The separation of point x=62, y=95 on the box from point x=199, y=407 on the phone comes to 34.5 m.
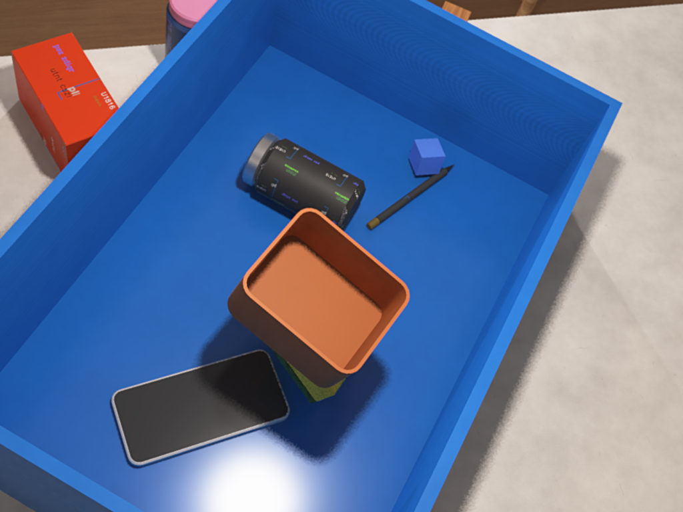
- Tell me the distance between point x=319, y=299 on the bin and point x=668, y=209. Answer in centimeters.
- 50.1 cm
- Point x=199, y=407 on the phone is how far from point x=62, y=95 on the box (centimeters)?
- About 34.5 cm, going by the photo. Is 34.5 m a typo?
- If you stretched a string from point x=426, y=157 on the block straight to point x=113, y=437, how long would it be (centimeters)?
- 44.9 cm
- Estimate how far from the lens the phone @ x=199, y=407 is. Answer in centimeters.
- 86.5 cm
